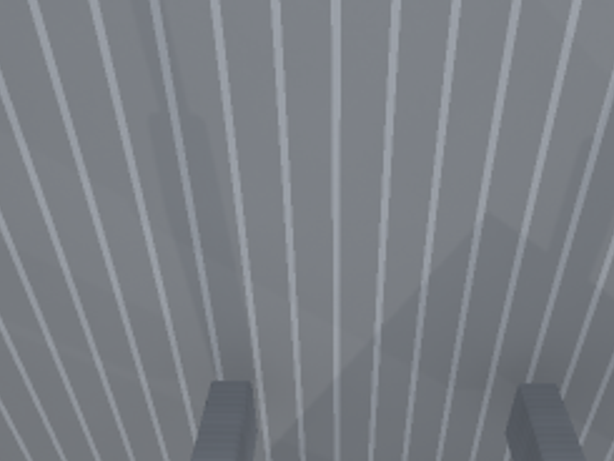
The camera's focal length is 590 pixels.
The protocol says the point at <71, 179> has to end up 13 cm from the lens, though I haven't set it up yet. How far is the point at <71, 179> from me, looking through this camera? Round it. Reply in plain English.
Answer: Maybe 12 cm.
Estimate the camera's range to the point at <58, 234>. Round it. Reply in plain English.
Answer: 13 cm or so.
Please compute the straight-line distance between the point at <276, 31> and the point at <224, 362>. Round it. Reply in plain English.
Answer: The distance is about 8 cm.
